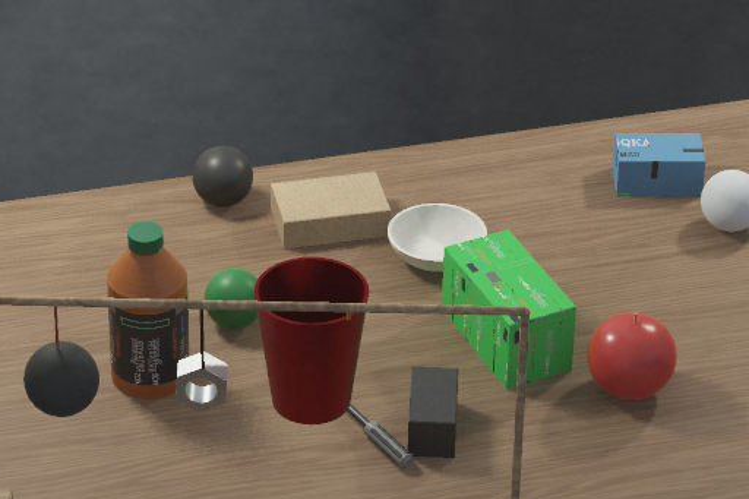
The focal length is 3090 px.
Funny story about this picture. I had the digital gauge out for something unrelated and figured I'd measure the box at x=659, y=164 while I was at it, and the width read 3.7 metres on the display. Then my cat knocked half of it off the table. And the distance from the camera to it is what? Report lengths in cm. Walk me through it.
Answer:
3.7 metres can't be right, so I'll go by the picture.
Actual size ≈ 5.9 cm
Edges: (659, 133), (659, 195)
Apparent size = 195 − 133 = 62 px
Distance = focal length × actual size ÷ apparent size = 3090 × 5.9 ÷ 62 = 294.0 cm
